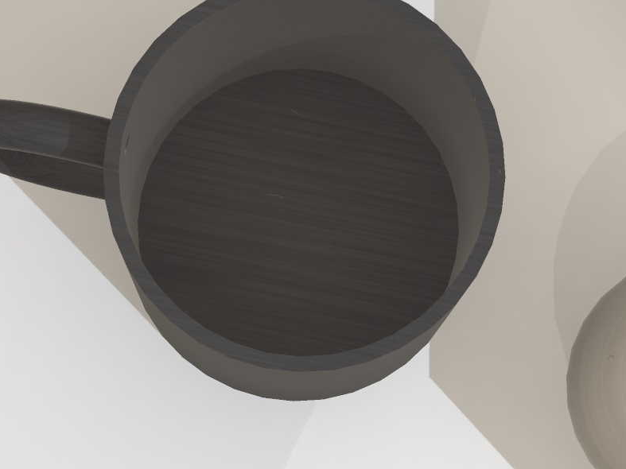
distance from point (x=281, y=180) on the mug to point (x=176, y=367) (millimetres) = 48
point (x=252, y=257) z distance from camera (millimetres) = 567
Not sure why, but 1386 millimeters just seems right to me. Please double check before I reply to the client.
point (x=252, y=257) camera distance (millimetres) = 567
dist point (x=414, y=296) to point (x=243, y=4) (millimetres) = 96
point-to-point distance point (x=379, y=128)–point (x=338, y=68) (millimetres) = 17
